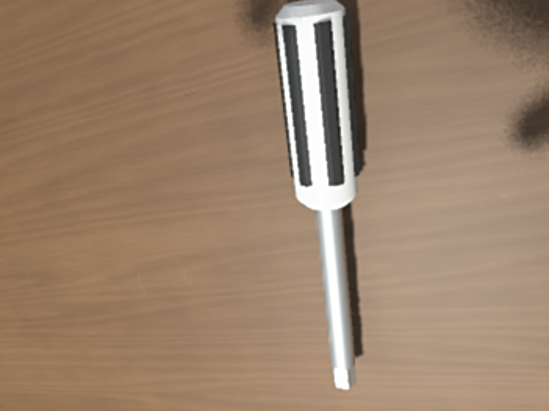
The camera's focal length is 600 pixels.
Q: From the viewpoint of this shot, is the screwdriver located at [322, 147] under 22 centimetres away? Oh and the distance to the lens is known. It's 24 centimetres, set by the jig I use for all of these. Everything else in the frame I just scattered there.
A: no
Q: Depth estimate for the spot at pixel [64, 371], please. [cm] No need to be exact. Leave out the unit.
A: 41
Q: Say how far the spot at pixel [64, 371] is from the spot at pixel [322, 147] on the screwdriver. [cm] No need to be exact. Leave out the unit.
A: 28
